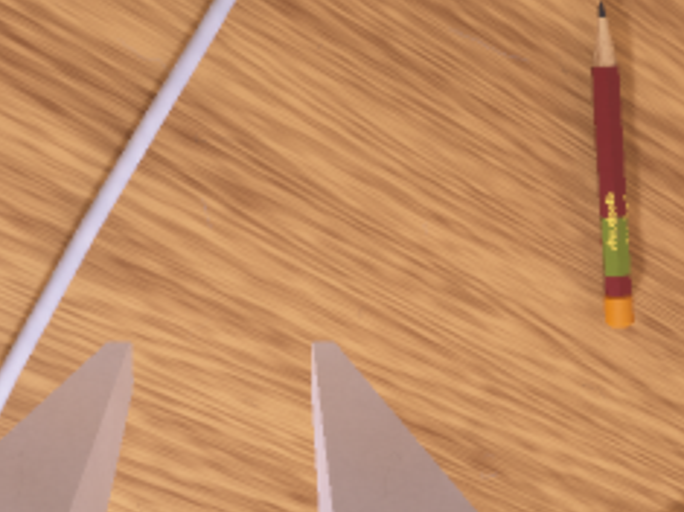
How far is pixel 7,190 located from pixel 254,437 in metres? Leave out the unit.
0.102
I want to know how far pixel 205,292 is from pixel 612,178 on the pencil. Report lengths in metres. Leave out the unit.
0.136
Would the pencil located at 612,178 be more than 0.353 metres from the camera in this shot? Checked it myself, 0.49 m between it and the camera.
Yes.
